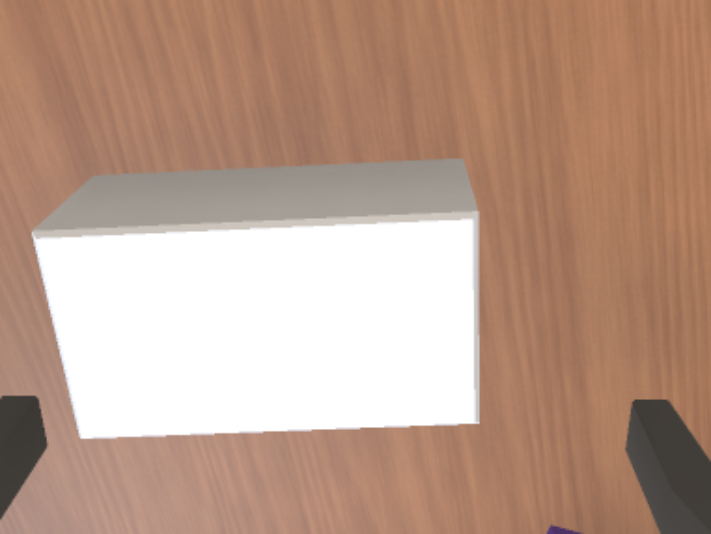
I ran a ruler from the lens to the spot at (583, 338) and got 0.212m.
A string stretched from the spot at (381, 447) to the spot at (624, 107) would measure 0.114m.
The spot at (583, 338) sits 0.212m from the camera.
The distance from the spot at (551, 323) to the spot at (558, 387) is 0.02m.
